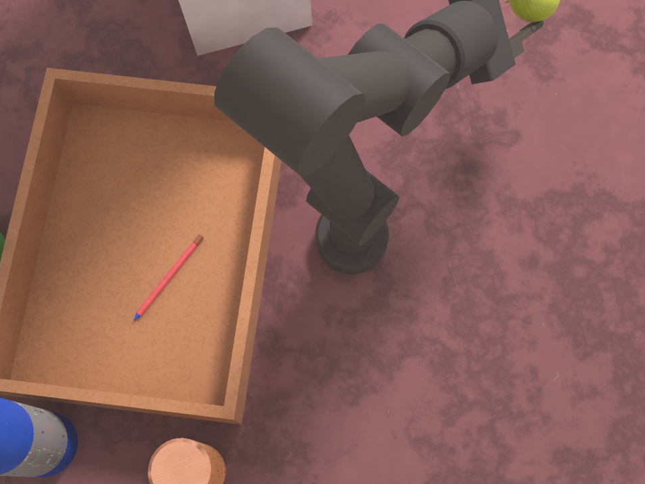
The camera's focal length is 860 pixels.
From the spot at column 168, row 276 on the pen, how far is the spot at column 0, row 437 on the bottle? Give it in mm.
307mm
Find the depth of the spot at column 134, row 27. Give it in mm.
1184mm
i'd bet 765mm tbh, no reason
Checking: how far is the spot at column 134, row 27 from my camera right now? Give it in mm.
1184mm
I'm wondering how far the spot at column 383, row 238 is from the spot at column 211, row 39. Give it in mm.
354mm
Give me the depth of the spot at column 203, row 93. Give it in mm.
1071mm
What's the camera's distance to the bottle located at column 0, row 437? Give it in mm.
828mm
